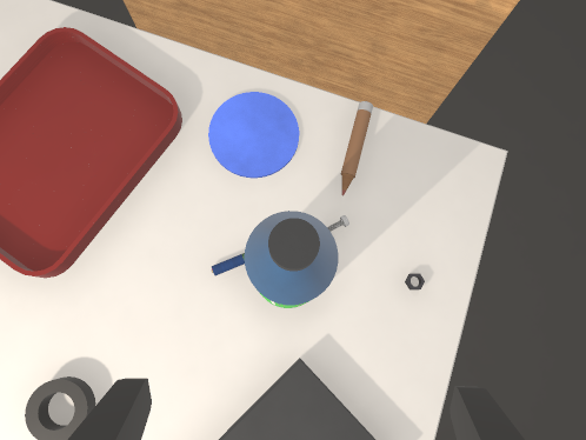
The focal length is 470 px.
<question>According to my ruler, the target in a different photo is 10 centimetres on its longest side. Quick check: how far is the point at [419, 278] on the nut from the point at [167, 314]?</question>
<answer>Approx. 25.2 centimetres.</answer>
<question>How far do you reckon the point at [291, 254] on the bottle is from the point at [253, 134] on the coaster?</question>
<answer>Approx. 25.5 centimetres.</answer>
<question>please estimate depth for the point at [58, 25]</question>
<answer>Approx. 52 centimetres.</answer>
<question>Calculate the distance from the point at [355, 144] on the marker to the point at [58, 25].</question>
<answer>Approx. 35.4 centimetres.</answer>
